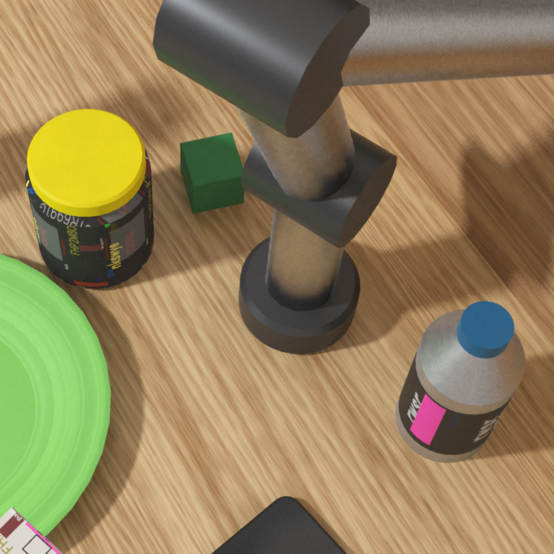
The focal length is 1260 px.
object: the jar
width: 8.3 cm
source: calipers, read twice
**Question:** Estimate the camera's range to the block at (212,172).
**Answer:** 91.9 cm

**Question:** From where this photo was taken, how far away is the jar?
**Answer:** 81.9 cm

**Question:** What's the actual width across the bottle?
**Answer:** 6.4 cm

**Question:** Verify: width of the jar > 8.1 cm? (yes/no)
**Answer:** Yes

